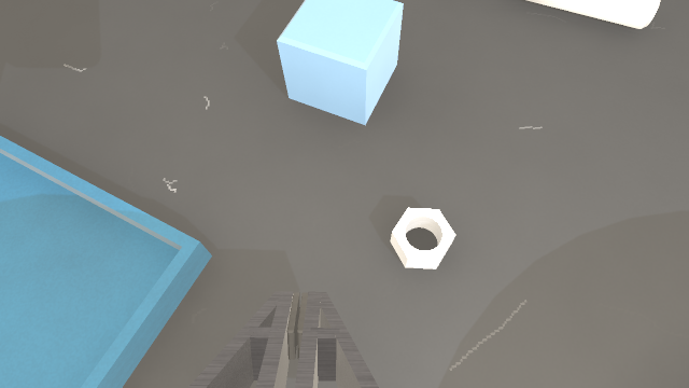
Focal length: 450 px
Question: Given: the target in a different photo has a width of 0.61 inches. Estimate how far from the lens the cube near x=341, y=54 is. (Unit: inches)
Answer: around 5 inches

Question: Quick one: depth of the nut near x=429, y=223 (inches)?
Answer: around 5 inches

